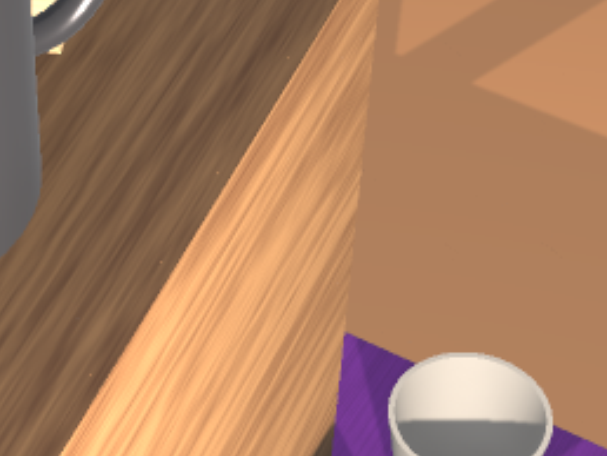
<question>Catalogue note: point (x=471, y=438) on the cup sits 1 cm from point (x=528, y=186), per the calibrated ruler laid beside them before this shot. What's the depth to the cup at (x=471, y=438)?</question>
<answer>1.113 meters</answer>
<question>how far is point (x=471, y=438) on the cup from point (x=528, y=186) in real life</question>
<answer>1 cm can't be right. It looks like about 1.018 meters.</answer>
